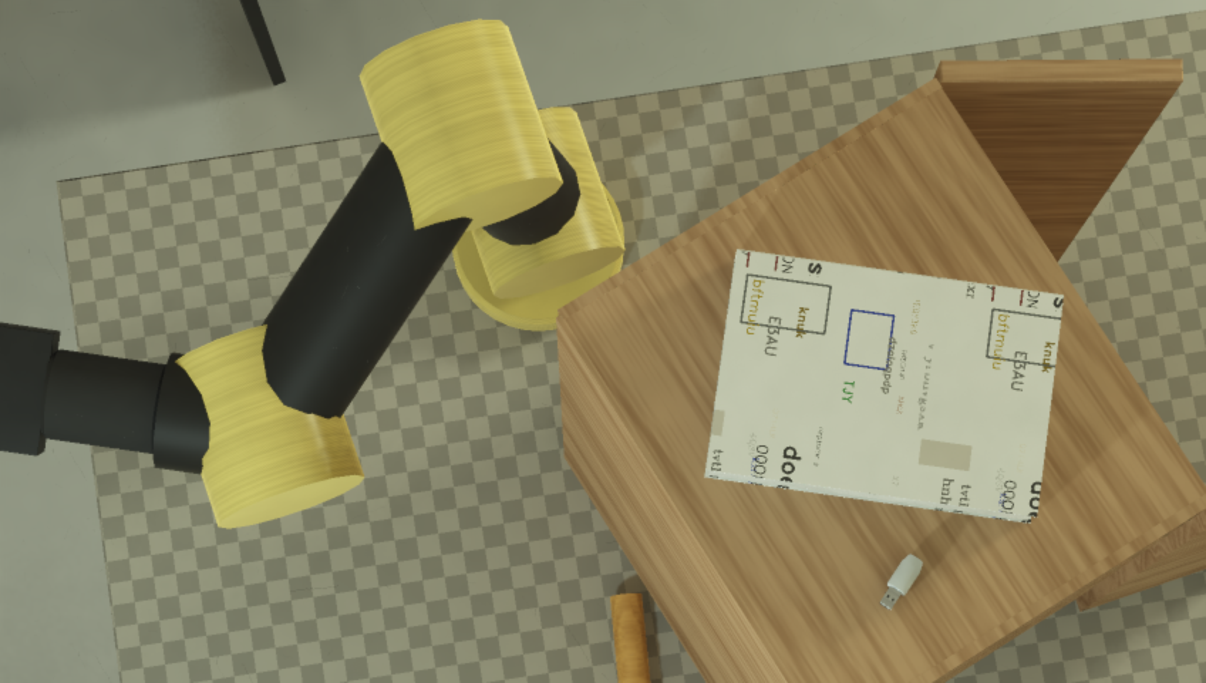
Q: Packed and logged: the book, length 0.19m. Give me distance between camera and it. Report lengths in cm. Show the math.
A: Real size ≈ 19.0 cm (as stated)
Edges: (720, 363), (1048, 409)
Size in pixels = sqrt((1048 - 720)^2 + (409 - 363)^2) = 331 px
Focal length ≈ 3280 px
Distance from the camera = focal length * real size / size in pixels = 3280 * 19.0 / 331 = 188.3 cm
